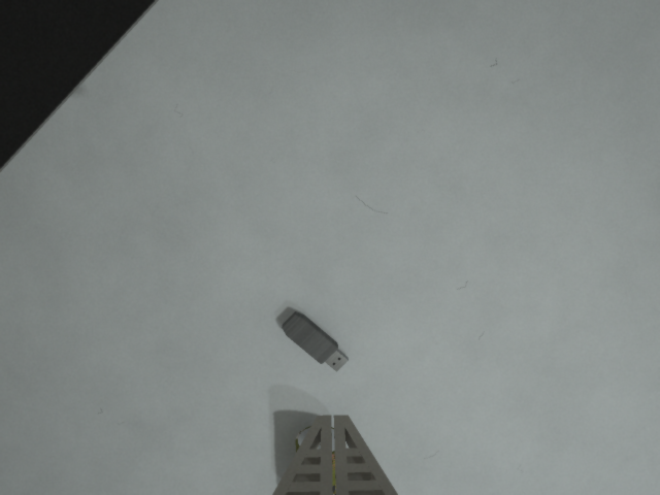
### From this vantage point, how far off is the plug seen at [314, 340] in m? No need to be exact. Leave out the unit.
0.32

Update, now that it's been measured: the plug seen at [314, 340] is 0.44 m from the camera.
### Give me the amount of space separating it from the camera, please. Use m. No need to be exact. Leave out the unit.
0.44

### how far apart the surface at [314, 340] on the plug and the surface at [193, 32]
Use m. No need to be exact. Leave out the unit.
0.28

